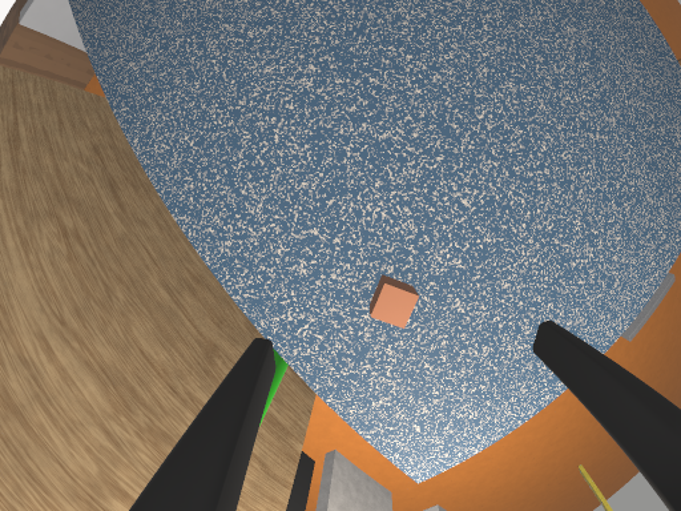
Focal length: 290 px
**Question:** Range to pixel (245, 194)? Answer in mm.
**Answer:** 315 mm.

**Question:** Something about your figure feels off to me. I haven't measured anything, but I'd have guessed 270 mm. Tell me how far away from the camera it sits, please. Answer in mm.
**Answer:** 315 mm.

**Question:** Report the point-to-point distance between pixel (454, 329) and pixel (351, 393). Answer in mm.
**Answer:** 155 mm.

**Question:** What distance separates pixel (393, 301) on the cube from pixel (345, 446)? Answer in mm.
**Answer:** 1517 mm.

